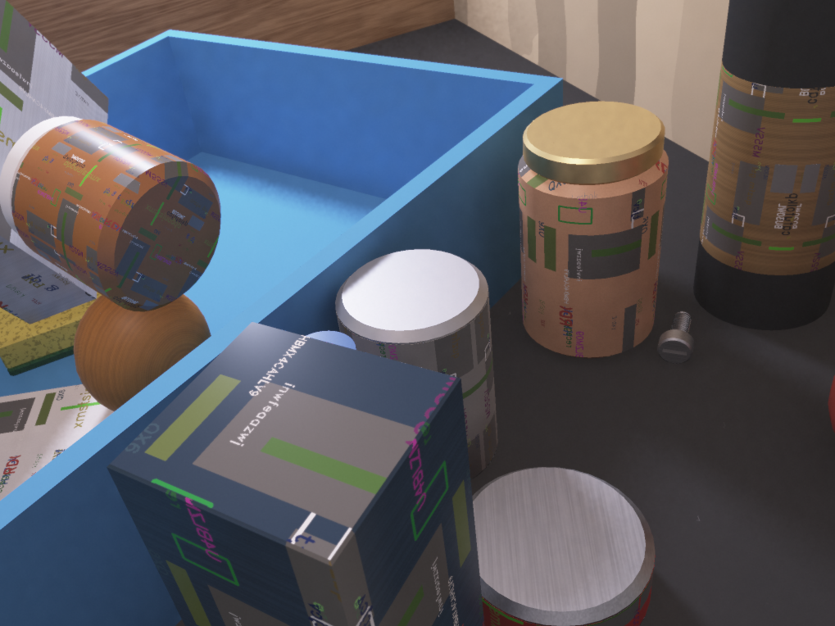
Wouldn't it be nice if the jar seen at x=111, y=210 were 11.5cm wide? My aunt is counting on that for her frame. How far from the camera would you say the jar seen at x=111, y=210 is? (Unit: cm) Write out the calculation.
True size: about 8.1 cm
Opposite edges: (74, 277), (142, 141)
Size in pixels = sqrt((142 - 74)^2 + (277 - 141)^2) = 152 px
Focal length: about 820 px
Distance = focal length * true size / size in pixels = 820 * 8.1 / 152 = 43.7 cm
